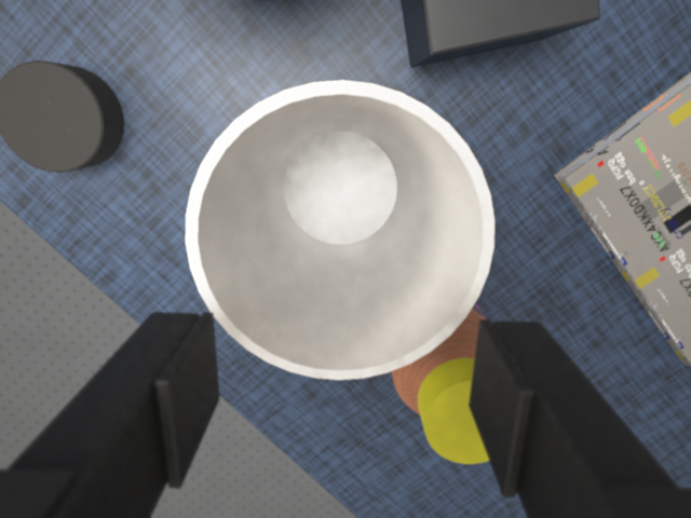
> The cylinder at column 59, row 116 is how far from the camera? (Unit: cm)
Approximately 18.9 cm.
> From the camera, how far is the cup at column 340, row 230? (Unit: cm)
Around 22.2 cm.
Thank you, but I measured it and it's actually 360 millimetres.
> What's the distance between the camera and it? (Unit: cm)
The depth is 36 cm.
